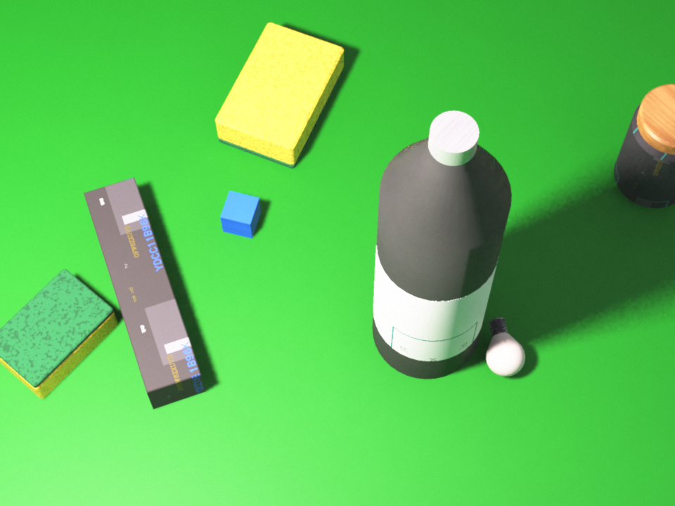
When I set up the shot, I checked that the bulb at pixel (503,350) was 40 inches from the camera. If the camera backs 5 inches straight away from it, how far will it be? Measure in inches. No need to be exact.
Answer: 45 inches
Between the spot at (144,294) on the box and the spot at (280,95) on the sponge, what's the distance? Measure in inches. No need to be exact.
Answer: about 8 inches
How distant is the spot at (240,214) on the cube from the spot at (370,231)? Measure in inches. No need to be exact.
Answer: about 4 inches
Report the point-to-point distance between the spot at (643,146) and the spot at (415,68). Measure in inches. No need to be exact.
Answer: about 9 inches
